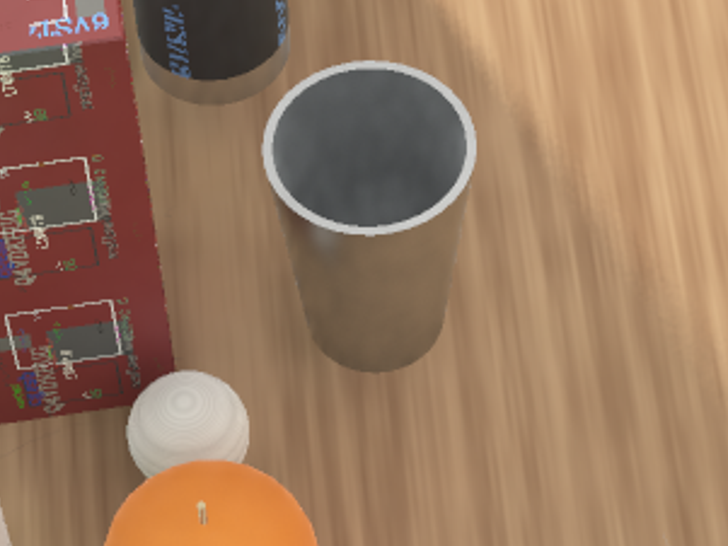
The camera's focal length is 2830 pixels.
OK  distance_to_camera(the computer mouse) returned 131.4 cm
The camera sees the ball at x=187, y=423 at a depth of 90.1 cm.
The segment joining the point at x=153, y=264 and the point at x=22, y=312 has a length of 4.6 cm.
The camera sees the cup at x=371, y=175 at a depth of 94.1 cm.
